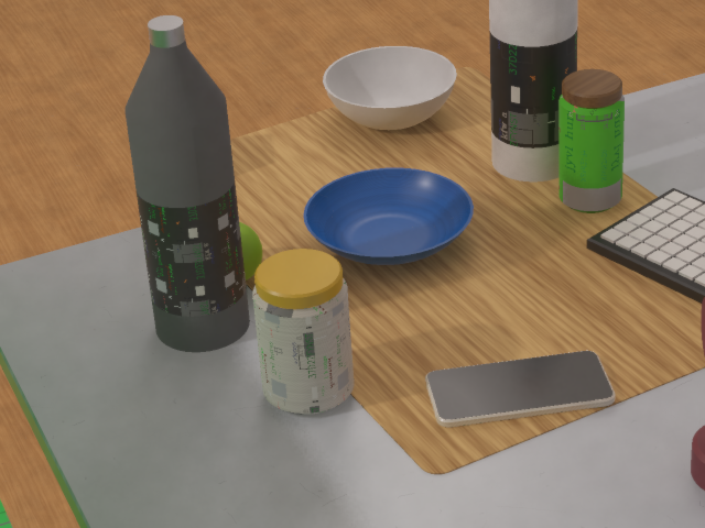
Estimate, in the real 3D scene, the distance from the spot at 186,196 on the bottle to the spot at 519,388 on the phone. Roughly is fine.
Straight line: 0.3 m.
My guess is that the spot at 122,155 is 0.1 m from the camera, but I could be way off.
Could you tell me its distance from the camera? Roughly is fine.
It's 3.2 m away.
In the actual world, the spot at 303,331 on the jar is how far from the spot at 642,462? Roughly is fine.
About 0.3 m apart.
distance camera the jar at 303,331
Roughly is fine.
Maybe 1.5 m.
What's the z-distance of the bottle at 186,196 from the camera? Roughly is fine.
1.6 m or so.
